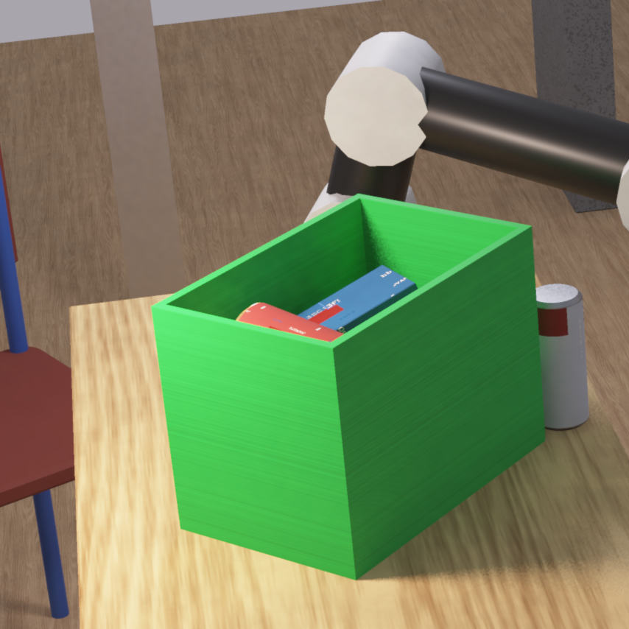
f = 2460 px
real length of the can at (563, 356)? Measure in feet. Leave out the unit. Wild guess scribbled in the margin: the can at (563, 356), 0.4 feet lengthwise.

0.5

